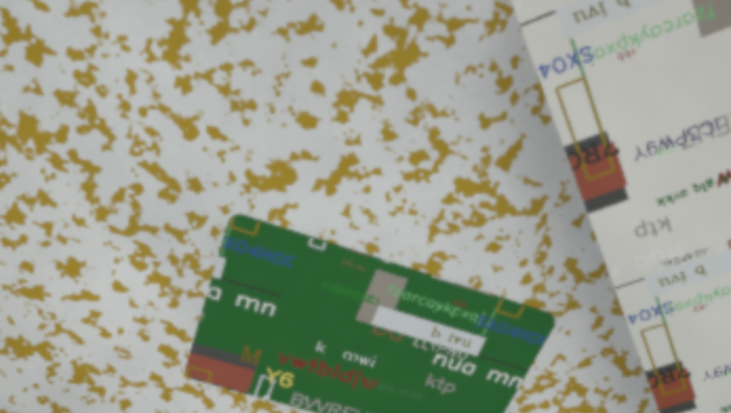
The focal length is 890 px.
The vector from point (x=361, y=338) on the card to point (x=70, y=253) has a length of 2.9 inches.
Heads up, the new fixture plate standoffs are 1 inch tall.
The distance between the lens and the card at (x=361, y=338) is 9.1 inches.
